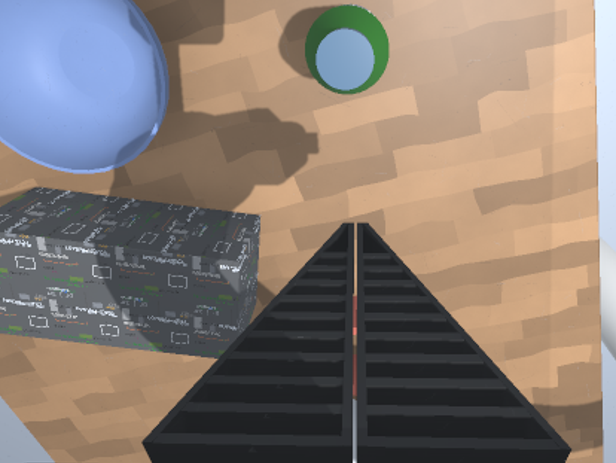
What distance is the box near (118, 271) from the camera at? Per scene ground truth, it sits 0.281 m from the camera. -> 0.281 m
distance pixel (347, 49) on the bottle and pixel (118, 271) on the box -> 0.2 m
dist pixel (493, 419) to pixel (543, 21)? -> 0.261 m
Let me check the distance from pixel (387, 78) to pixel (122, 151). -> 0.173 m
